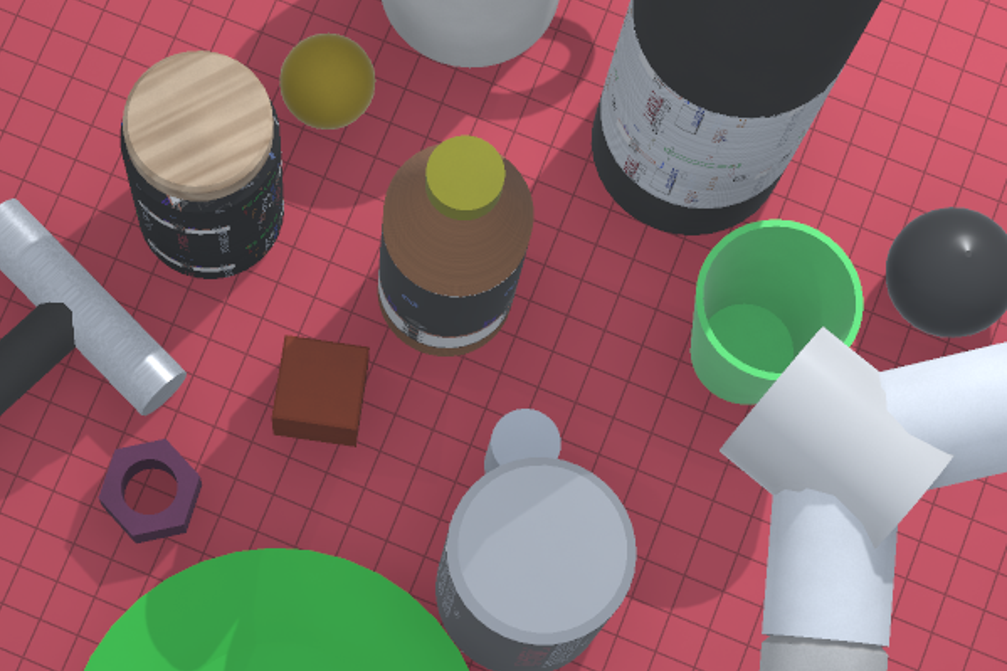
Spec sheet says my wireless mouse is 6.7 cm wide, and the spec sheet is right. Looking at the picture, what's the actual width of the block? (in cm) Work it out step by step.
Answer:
Distance from the camera: about 103.9 cm
Edges: (278, 384), (361, 397)
Apparent span = sqrt((361 - 278)^2 + (397 - 384)^2) = 84 px
Focal length: about 2440 px
Actual span = distance from the camera * apparent span / focal length = 103.9 * 84 / 2440 = 3.6 cm
